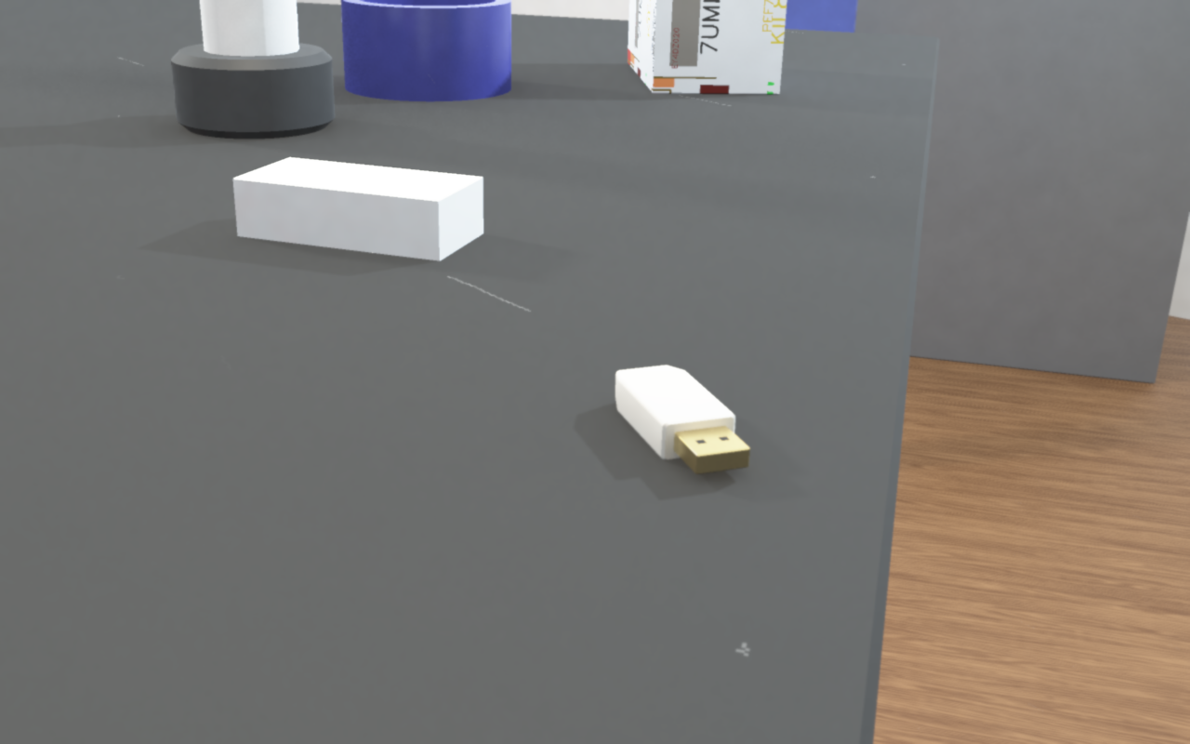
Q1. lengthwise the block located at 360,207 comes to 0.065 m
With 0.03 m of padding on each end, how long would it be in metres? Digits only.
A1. 0.125

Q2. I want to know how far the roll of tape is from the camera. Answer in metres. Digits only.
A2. 0.526

